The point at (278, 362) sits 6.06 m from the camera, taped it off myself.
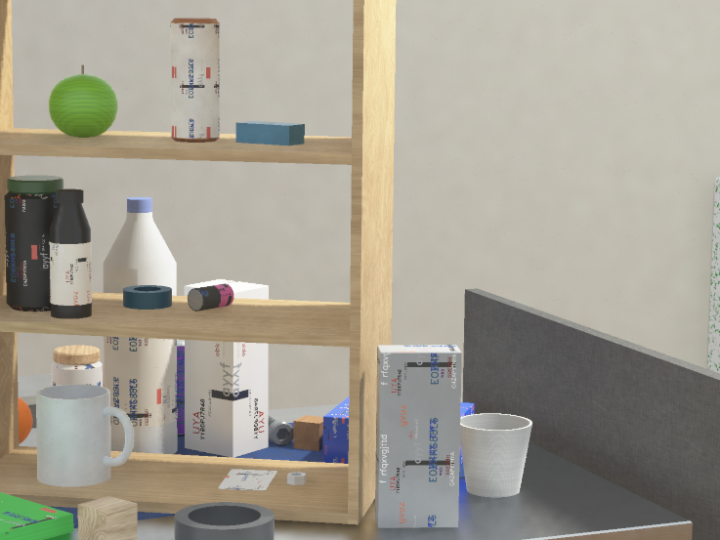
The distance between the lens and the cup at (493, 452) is 2.34 m.
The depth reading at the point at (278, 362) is 6.06 m.
